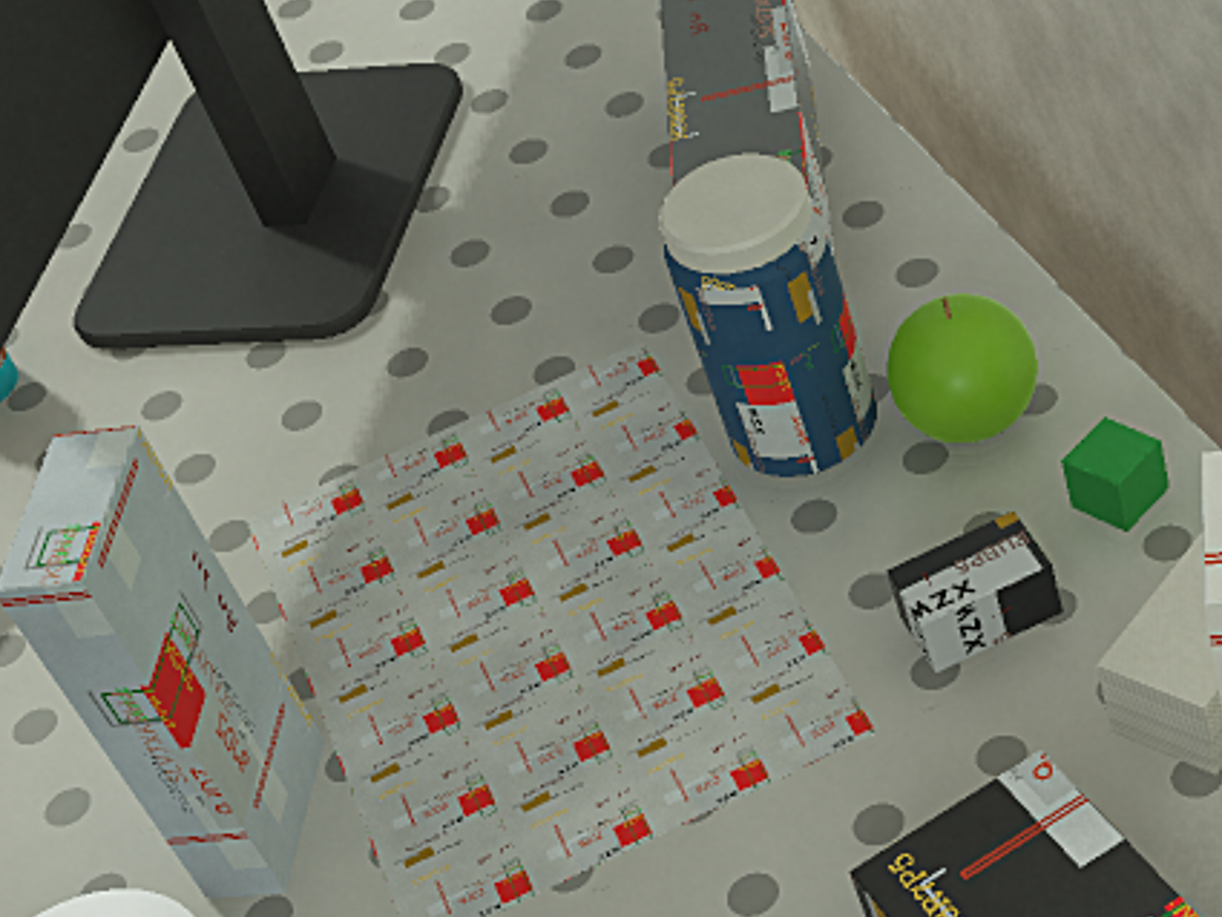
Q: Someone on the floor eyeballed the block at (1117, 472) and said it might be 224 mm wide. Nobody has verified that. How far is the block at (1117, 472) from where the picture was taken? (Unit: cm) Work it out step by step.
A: True span ≈ 4.4 cm
Edges: (1082, 510), (1150, 436)
Span in the image = sqrt((1150 - 1082)^2 + (510 - 436)^2) = 100 px
Focal length ≈ 2610 px
Depth = focal length * true span / span in the image = 2610 * 4.4 / 100 = 114.8 cm
